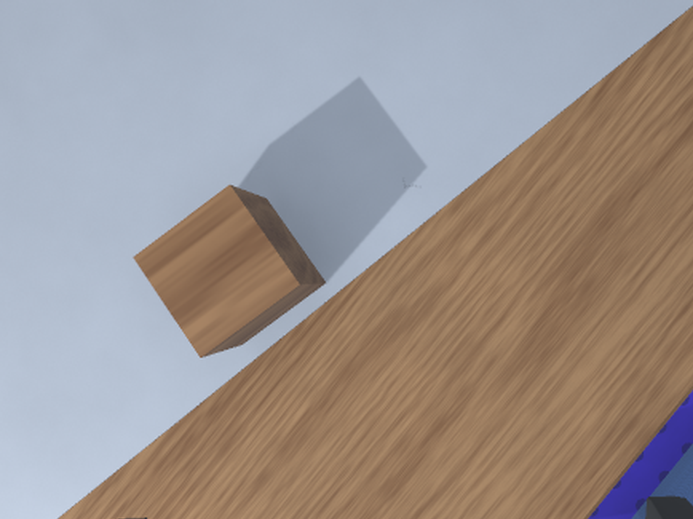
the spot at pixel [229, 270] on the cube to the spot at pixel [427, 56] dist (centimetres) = 12
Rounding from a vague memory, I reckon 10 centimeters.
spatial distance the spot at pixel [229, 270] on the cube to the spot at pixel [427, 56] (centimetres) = 12
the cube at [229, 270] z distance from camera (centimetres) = 24
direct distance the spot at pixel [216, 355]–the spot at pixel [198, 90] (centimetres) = 11
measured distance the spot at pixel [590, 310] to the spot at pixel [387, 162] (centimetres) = 10
